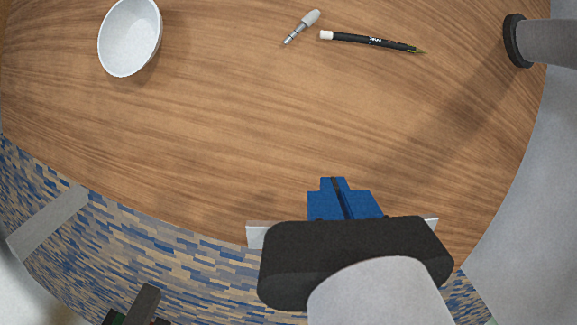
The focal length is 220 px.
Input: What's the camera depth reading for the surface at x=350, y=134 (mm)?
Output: About 246 millimetres.
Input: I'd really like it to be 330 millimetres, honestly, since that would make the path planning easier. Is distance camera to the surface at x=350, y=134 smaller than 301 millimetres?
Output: Yes
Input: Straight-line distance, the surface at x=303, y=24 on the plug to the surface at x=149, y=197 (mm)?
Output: Approximately 297 millimetres.
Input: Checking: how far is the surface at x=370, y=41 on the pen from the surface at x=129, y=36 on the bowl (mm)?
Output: About 280 millimetres.
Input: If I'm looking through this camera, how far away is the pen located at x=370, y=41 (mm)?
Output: Around 200 millimetres.
